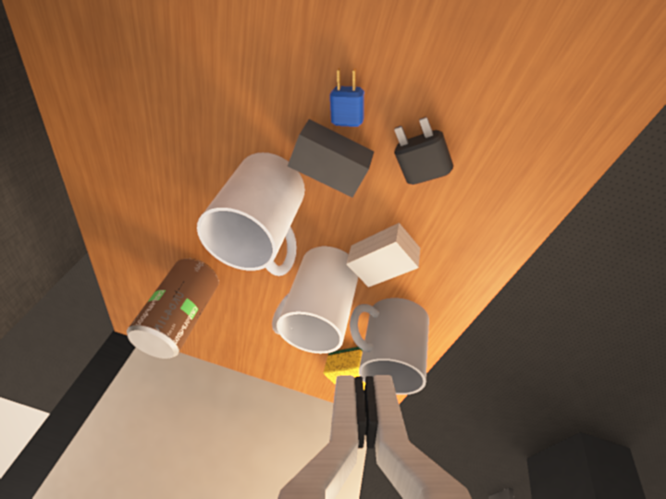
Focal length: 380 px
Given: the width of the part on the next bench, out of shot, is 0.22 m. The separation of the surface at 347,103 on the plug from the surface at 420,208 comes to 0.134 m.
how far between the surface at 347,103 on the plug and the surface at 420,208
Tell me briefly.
Using the given value, 0.134 m.
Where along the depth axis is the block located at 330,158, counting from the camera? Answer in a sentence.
The depth is 0.341 m.
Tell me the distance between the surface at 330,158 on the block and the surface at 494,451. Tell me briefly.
2.707 m
